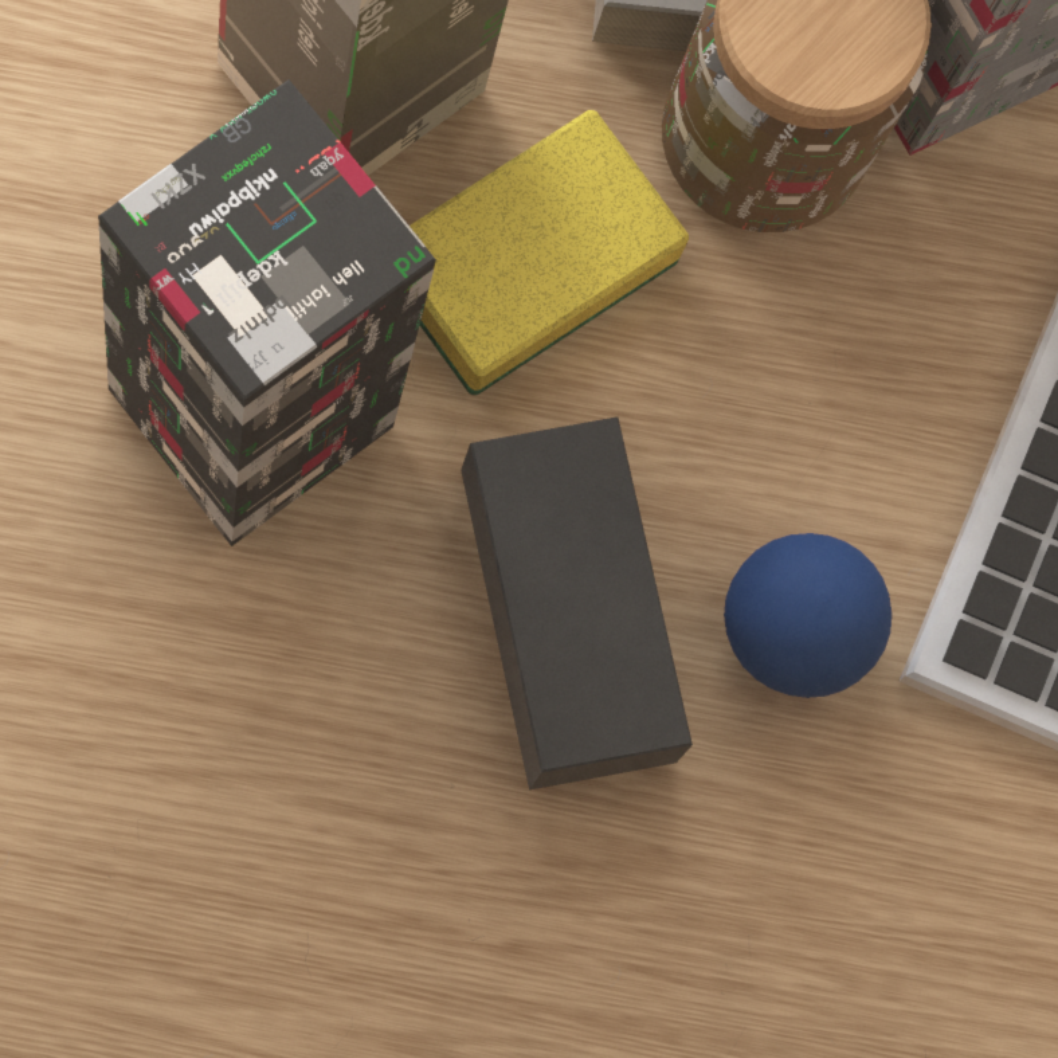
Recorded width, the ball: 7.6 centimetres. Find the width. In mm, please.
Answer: 76 mm
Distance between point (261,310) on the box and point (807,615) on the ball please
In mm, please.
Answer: ~328 mm
